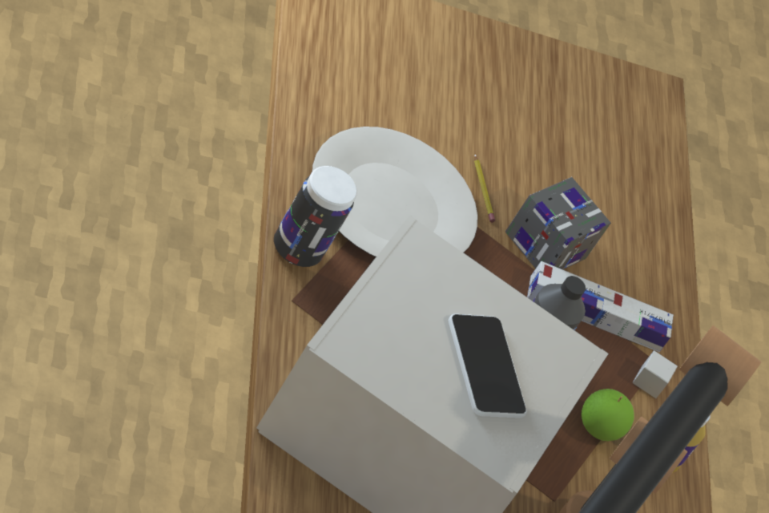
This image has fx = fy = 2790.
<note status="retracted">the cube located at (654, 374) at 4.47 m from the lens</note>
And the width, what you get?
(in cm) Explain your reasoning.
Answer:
Distance ~ 375.1 cm
Edge pixels: (642, 366), (667, 382)
Apparent size = sqrt((667 - 642)**2 + (382 - 366)**2) = 30 px
Physical size = distance * apparent size / focal length = 375.1 * 30 / 2790 = 4.0 cm
